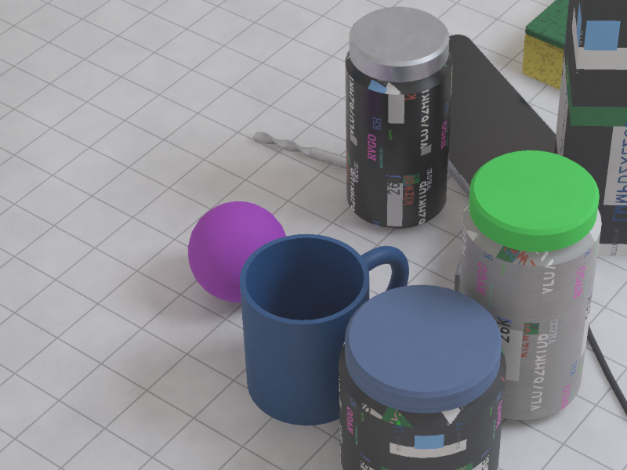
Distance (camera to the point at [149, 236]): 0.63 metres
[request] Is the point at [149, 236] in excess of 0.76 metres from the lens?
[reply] no
